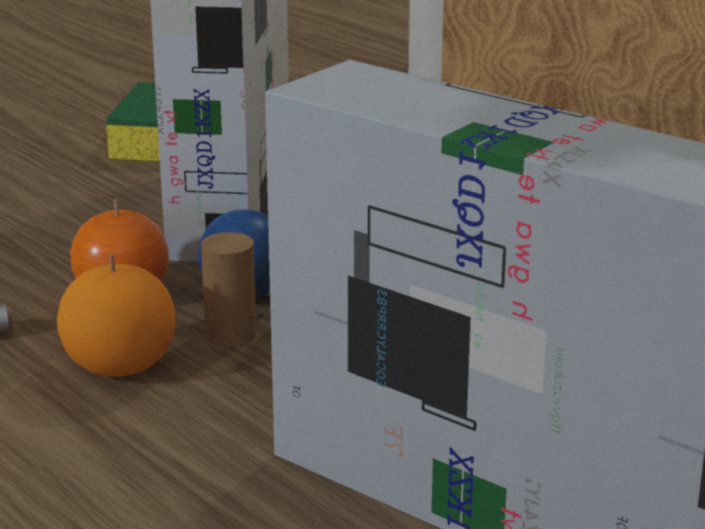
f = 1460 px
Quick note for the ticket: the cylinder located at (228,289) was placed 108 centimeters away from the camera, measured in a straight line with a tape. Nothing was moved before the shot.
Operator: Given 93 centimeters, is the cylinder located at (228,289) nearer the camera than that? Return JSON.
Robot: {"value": false}
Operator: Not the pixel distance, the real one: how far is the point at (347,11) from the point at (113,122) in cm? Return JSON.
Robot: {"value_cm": 60}
